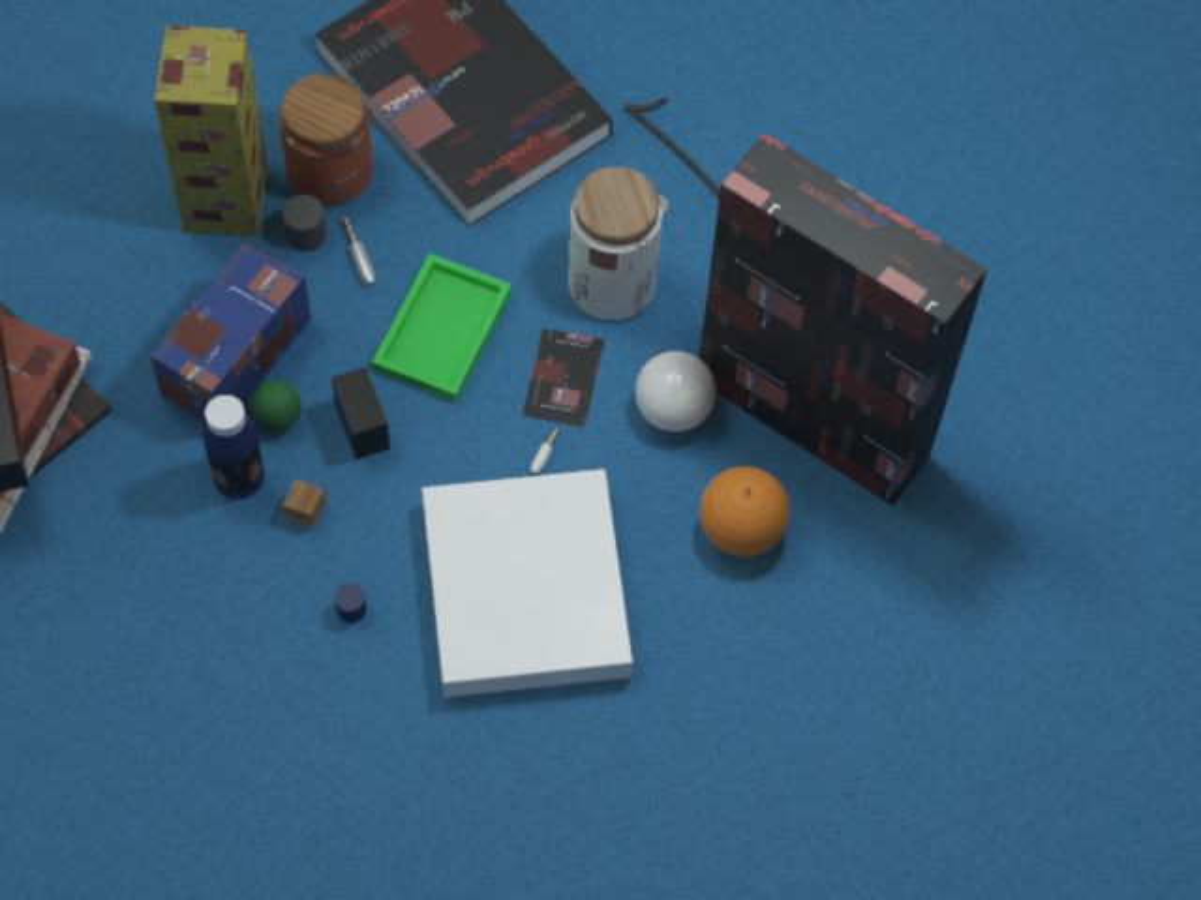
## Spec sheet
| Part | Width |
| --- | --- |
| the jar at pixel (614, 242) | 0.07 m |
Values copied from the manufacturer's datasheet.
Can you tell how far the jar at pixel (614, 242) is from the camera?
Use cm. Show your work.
True size = 7.0 cm (your figure)
Edges: (571, 241), (660, 245)
Size in pixels = sqrt((660 - 571)^2 + (245 - 241)^2) = 89 px
Focal length: about 2650 px
Depth = focal length * true size / size in pixels = 2650 * 7.0 / 89 = 208.4 cm
